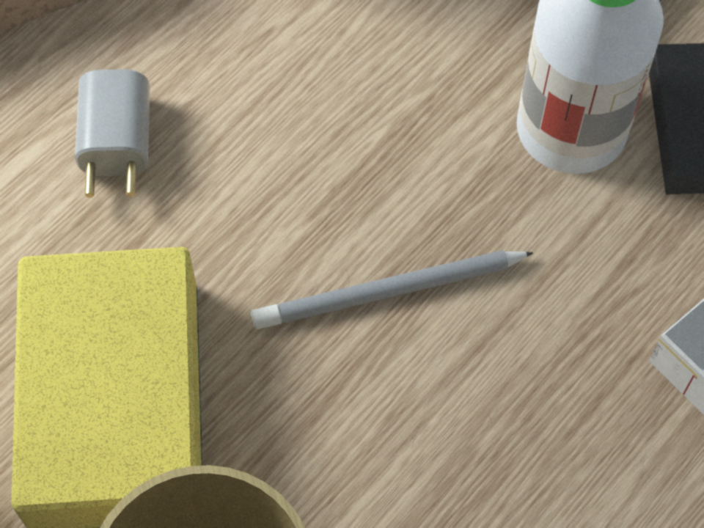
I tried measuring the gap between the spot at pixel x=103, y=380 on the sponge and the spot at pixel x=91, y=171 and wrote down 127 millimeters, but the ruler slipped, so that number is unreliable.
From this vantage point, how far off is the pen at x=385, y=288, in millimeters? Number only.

688

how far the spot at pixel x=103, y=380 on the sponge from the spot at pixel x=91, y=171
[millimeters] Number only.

117

